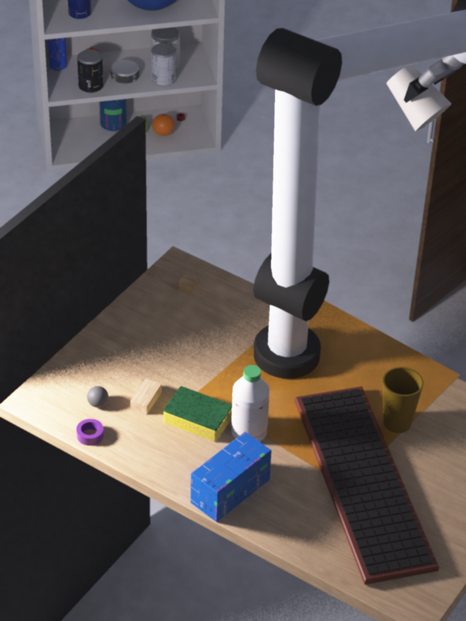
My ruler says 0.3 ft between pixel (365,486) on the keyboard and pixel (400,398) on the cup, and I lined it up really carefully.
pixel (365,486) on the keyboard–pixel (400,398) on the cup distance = 0.3 ft
